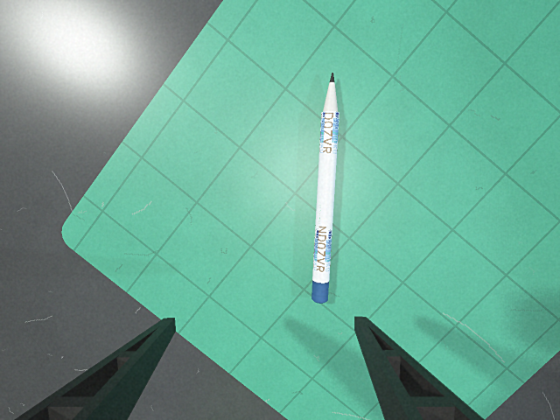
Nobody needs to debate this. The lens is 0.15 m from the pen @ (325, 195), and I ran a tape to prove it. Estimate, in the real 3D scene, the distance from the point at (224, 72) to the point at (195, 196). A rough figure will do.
approx. 0.06 m
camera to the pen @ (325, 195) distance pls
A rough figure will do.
0.15 m
